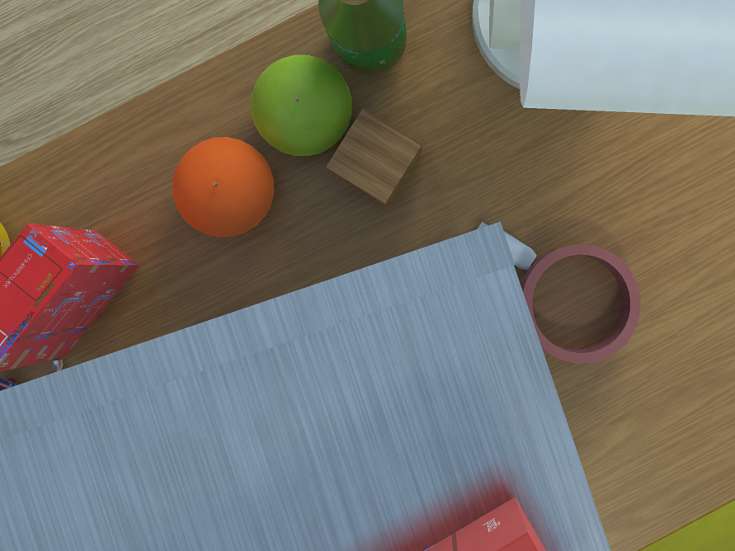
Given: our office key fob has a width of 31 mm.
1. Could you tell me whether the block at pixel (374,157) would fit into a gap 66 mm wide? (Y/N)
Y
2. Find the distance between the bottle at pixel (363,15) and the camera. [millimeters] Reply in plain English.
The depth is 923 mm.
